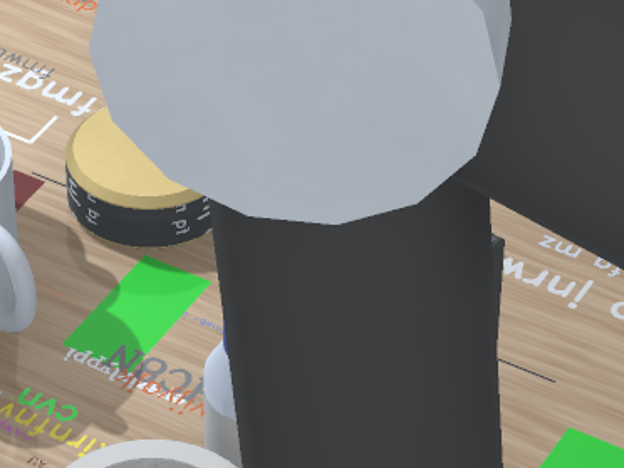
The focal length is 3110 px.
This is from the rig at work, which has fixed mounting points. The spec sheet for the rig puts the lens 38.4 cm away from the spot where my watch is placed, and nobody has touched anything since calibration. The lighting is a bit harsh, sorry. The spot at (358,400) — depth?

91.4 cm

